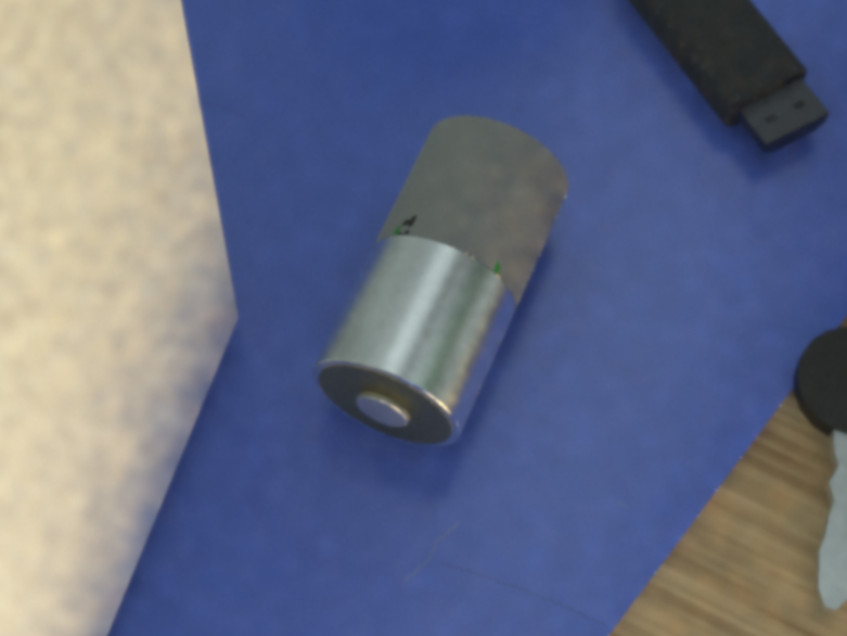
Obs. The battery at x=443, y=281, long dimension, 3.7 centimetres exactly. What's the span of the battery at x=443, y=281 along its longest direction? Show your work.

Real size ≈ 3.7 cm, as given
No estimate is needed, so the answer is 3.7 cm.
